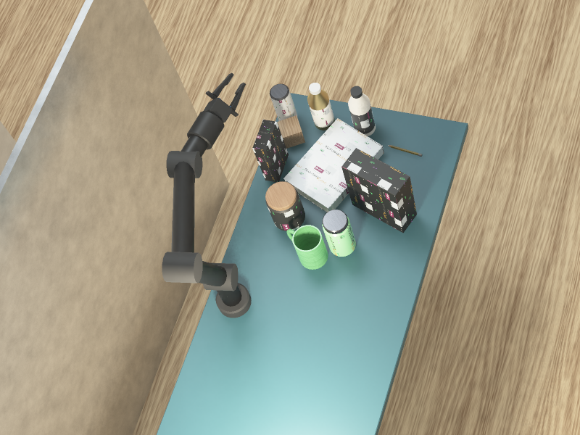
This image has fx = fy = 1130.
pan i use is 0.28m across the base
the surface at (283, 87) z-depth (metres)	2.99
